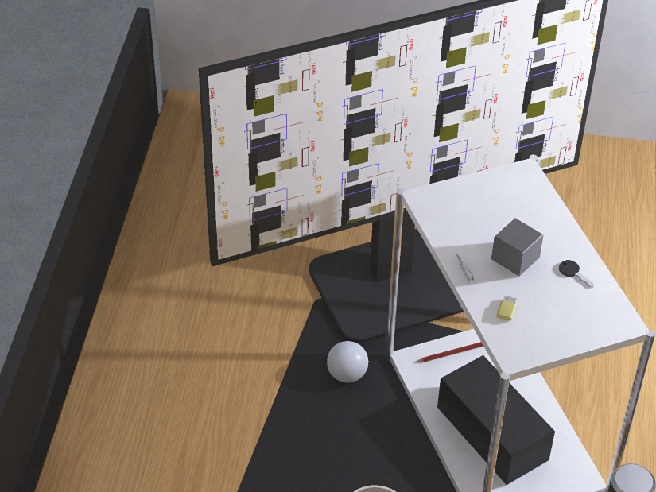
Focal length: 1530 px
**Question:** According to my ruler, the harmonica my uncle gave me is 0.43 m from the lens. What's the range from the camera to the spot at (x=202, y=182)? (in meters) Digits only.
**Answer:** 2.36

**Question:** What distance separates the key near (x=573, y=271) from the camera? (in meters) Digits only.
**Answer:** 1.8

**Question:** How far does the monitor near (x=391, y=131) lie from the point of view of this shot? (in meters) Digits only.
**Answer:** 1.99

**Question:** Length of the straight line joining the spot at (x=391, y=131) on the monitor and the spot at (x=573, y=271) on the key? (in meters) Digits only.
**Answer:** 0.33

